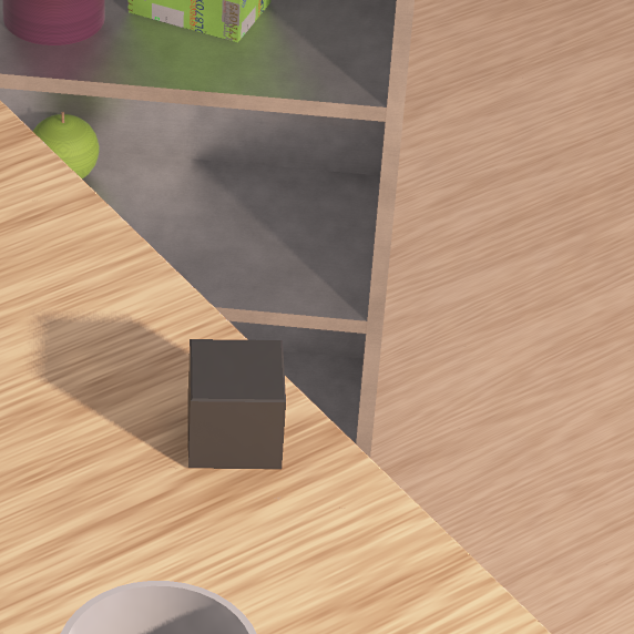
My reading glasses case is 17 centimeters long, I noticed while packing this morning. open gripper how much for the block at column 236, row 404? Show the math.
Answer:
Distance ≈ 117.9 cm
Opposite edges: (187, 404), (285, 404)
Size in the image = 285 − 187 = 98 px
Focal length ≈ 2500 px
Actual size = distance × size in the image ÷ focal length = 117.9 × 98 ÷ 2500 = 4.6 cm
